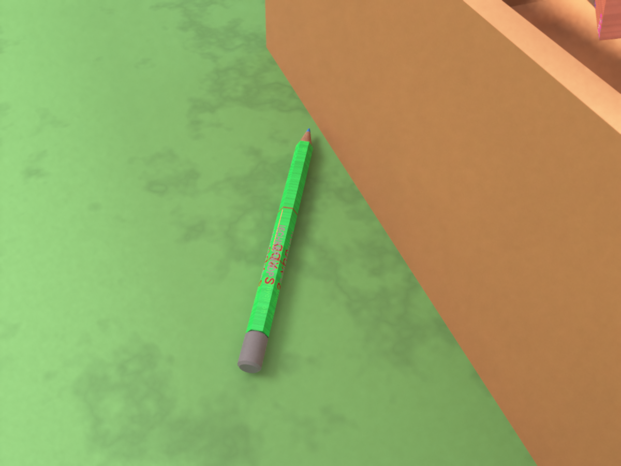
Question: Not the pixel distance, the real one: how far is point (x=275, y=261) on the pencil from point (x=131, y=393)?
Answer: About 8 cm.

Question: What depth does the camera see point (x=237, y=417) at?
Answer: About 19 cm.

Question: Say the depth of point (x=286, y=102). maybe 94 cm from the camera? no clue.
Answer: About 32 cm.

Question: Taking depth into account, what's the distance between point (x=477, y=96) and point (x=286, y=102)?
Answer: About 17 cm.

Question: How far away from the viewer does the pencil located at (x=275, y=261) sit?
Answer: About 23 cm.

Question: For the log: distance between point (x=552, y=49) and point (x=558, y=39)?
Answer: About 27 cm.

